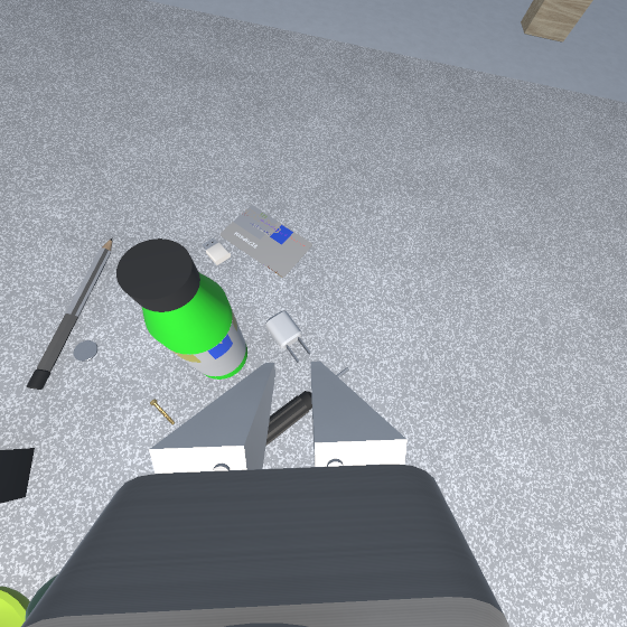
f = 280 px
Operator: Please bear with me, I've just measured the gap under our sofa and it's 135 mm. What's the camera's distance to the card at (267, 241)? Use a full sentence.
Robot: The scene depth at the card at (267, 241) is 301 mm.
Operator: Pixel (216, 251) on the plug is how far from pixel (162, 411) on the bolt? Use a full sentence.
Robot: The vector from pixel (162, 411) on the bolt to pixel (216, 251) on the plug has a length of 154 mm.
